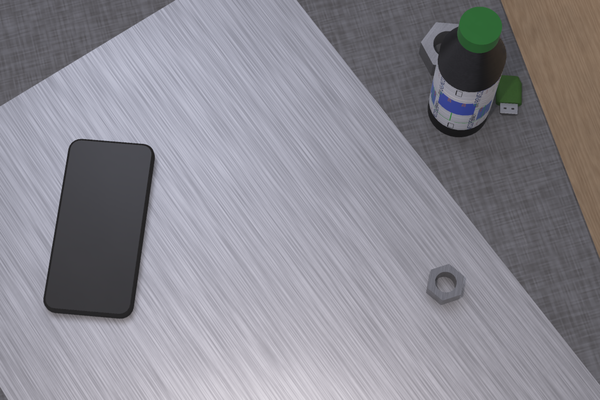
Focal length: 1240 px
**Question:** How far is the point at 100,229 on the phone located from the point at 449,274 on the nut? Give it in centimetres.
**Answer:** About 27.2 cm

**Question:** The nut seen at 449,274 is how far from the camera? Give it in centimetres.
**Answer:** About 94.8 cm

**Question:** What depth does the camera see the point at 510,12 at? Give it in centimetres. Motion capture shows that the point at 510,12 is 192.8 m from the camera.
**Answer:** It looks closer to 192.8 cm, so I'd double-check that 192.8 m.

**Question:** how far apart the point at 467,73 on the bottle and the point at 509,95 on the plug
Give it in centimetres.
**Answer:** About 11.4 cm

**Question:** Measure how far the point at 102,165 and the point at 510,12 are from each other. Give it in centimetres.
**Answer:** About 109.3 cm

